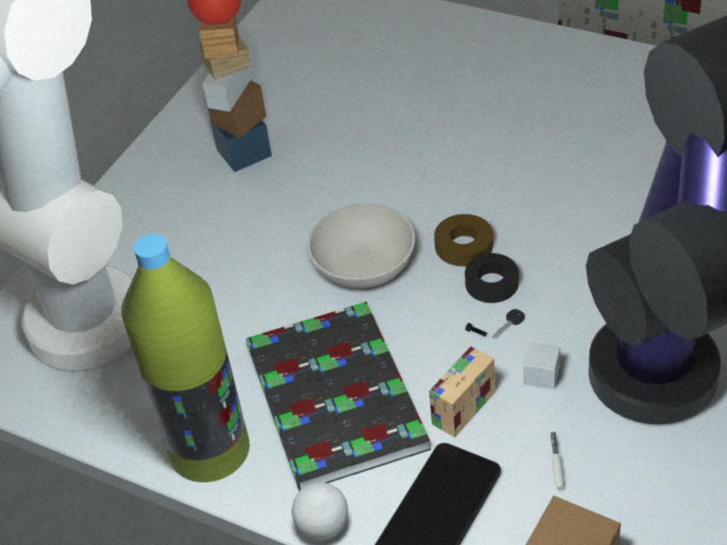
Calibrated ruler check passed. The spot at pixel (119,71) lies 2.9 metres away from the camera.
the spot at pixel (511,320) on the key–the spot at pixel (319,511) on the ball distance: 0.3 metres
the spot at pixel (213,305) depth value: 1.1 metres
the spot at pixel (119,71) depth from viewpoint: 2.9 metres
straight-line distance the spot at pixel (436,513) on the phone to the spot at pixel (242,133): 0.5 metres
